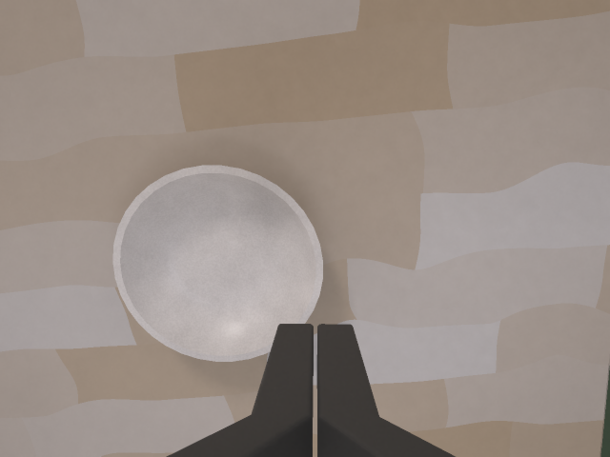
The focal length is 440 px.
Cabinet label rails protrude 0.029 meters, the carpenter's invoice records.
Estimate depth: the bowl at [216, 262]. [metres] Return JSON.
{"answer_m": 0.196}

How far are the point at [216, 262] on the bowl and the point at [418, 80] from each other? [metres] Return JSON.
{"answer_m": 0.116}

